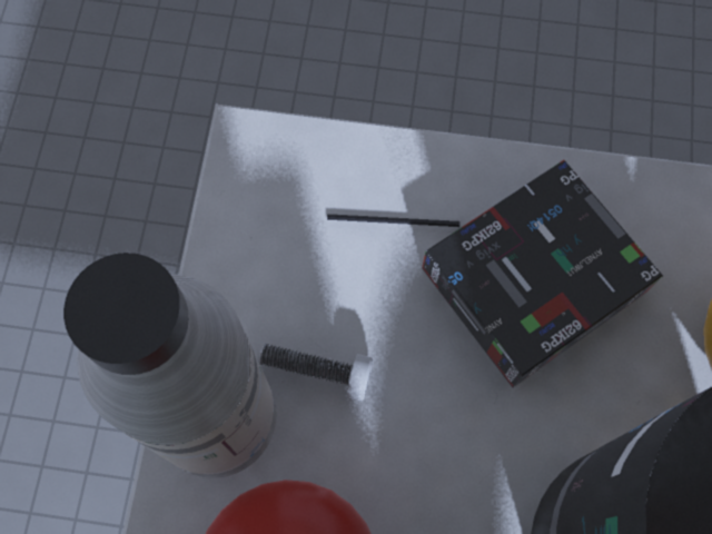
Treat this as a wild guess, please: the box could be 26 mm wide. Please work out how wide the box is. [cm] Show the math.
Distance from the camera ≈ 38.6 cm
Opposite edges: (463, 323), (612, 217)
Size in the image = √((612 - 463)² + (323 - 217)²) = 183 px
Focal length ≈ 890 px
Real size = distance from the camera × size in the image / focal length = 38.6 × 183 / 890 = 7.9 cm
